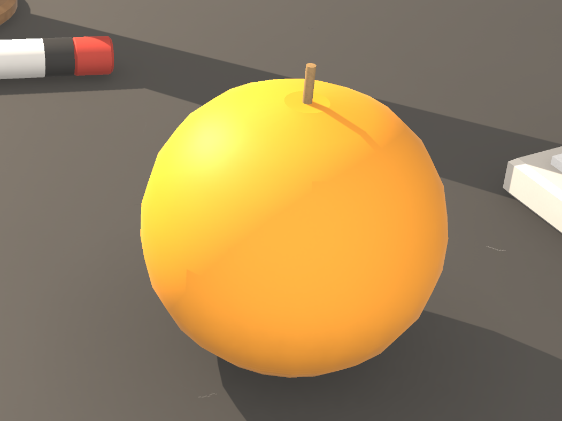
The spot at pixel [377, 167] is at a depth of 338mm.
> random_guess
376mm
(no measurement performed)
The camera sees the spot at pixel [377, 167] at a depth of 338mm.
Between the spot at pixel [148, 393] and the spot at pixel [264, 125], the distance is 78mm.
